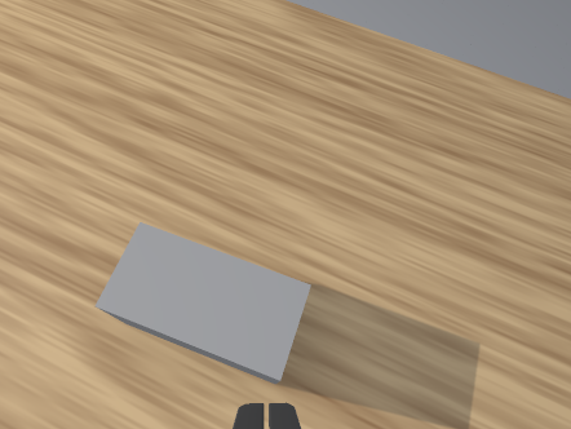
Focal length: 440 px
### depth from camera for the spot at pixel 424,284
It's roughly 29.7 centimeters from the lens.

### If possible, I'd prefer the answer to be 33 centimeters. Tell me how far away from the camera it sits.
Its depth is about 29.7 centimeters.

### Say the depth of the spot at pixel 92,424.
Roughly 25.6 centimeters from the viewpoint.

